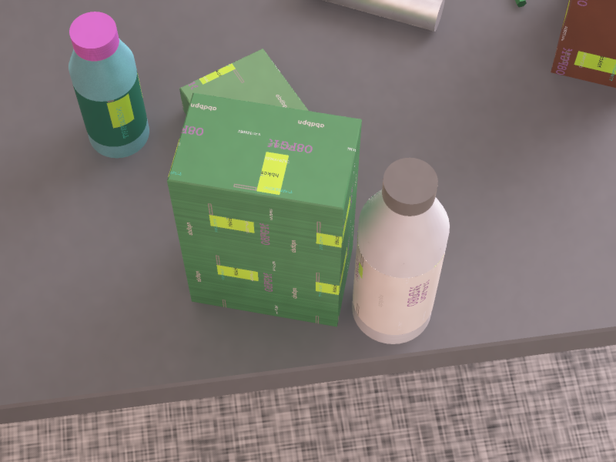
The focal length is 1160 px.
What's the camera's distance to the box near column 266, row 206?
Around 0.64 m.

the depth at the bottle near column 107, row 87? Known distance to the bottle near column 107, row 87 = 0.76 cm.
That 0.76 cm doesn't fit this picture. I'd estimate 0.76 m.

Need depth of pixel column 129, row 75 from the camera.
Around 0.77 m.

